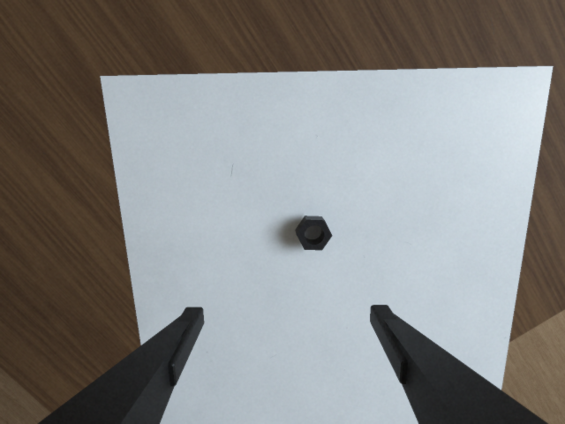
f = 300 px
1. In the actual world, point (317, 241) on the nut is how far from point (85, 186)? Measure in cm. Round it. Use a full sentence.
The segment joining point (317, 241) on the nut and point (85, 186) has a length of 19 centimeters.
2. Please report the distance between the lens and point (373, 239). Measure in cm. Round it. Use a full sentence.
The camera is separated from point (373, 239) by 26 centimeters.
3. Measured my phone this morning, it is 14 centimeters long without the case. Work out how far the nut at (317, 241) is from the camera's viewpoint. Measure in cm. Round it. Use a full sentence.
Measured from the camera, the nut at (317, 241) is 25 centimeters away.
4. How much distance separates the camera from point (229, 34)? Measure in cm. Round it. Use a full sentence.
The depth of point (229, 34) is 22 centimeters.
